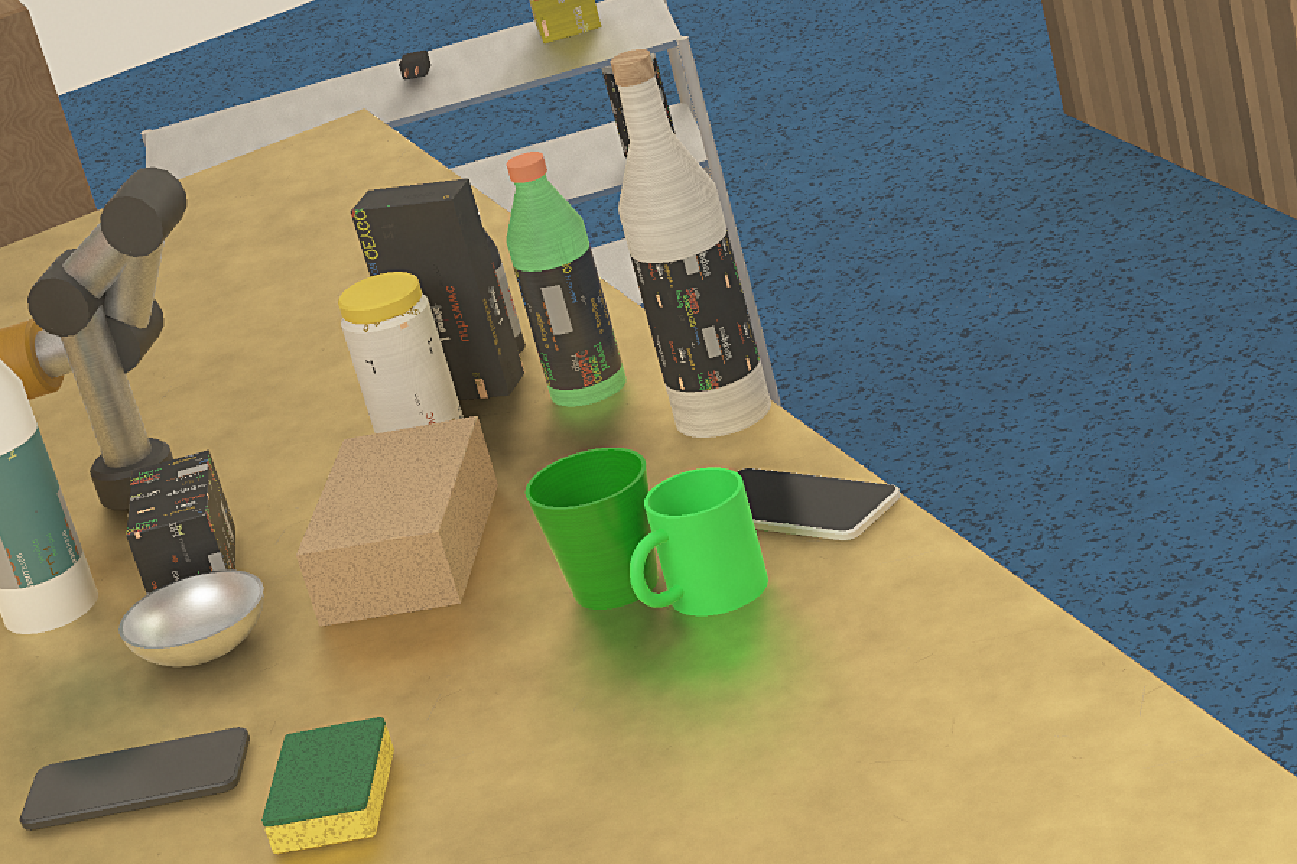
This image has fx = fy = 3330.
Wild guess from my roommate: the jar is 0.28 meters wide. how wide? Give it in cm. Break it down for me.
Distance ≈ 262.3 cm
Edges: (354, 366), (439, 340)
Size in the image = √((439 - 354)² + (366 - 340)²) = 89 px
Physical size = distance · size in the image / focal length = 262.3 · 89 / 3330 = 7.0 cm
